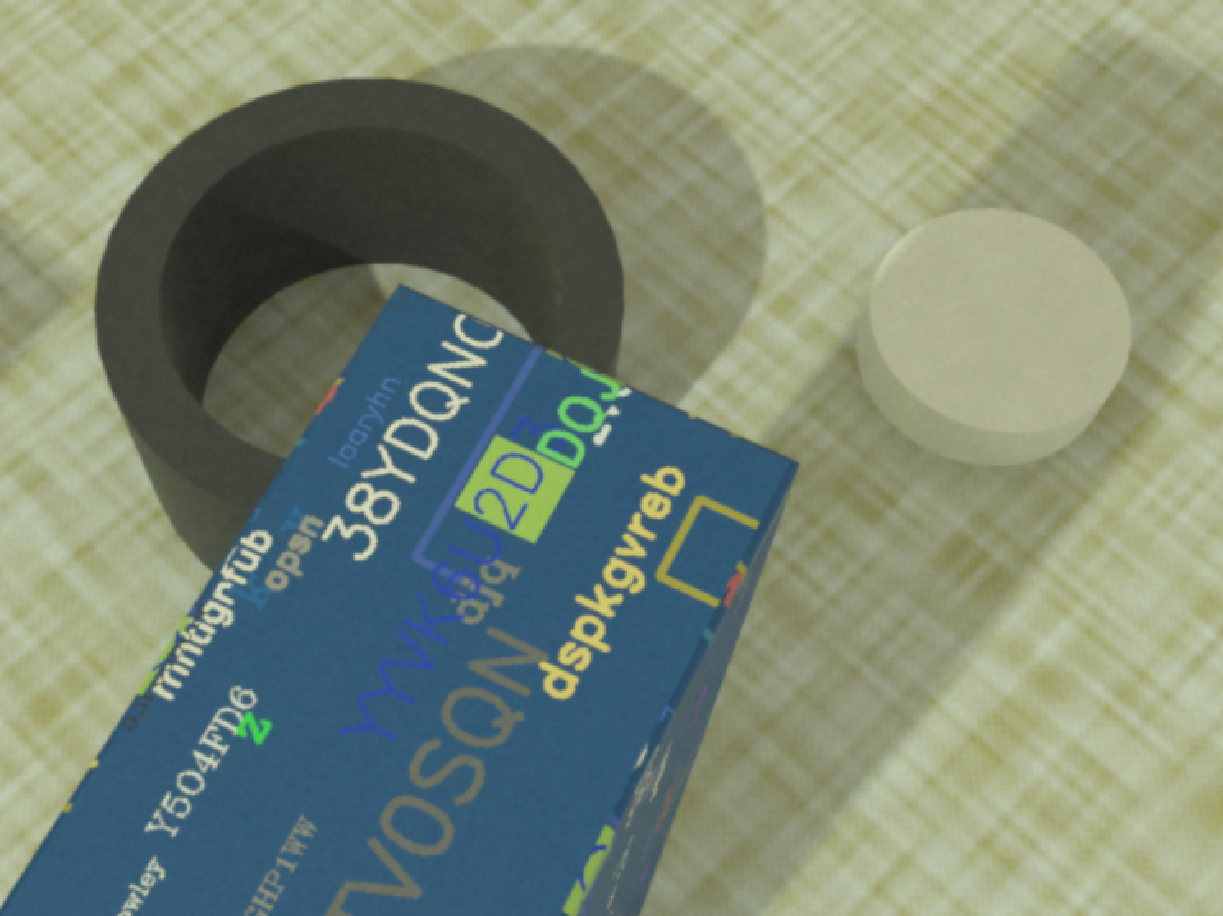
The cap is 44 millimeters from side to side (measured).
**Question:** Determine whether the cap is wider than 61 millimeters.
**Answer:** No

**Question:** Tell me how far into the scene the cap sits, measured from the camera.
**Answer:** 290 millimeters.

